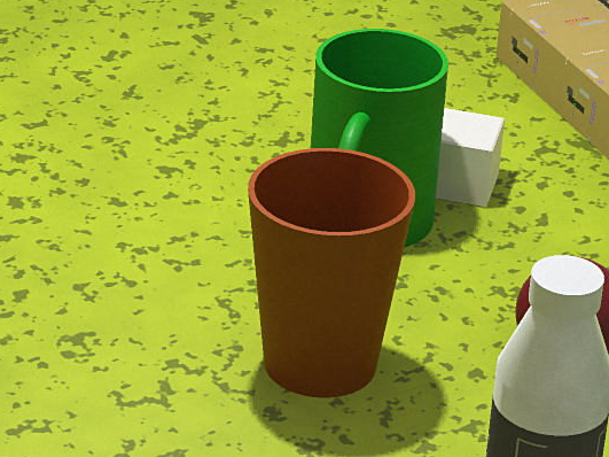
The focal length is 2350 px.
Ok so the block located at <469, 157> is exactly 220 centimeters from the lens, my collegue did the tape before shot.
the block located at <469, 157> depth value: 220 centimeters
